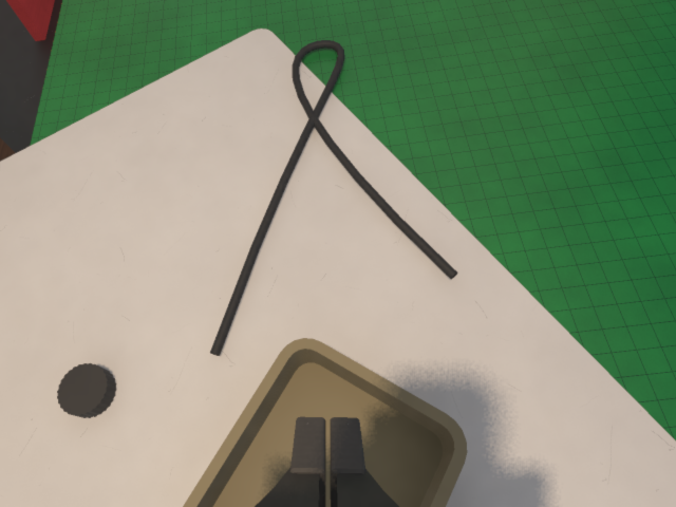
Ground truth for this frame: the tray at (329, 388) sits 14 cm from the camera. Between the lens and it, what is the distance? The tray at (329, 388) has a depth from the camera of 14 cm.
